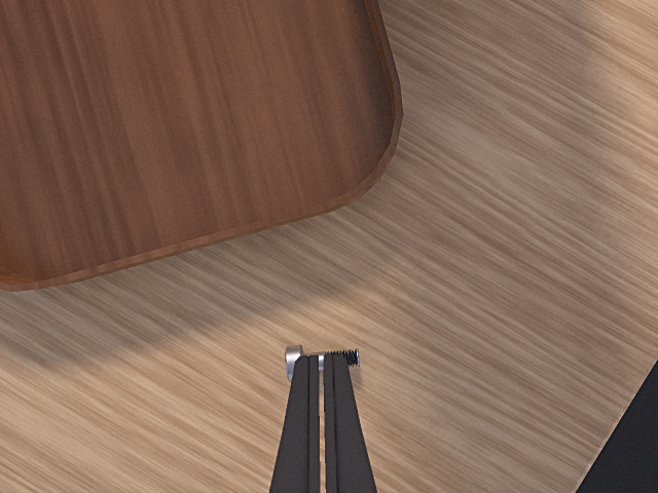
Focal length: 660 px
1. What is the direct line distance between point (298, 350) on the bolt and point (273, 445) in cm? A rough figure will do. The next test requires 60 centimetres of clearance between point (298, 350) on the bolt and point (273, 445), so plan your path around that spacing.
Straight line: 3 centimetres.
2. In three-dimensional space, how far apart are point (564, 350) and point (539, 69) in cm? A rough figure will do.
It's about 9 centimetres.
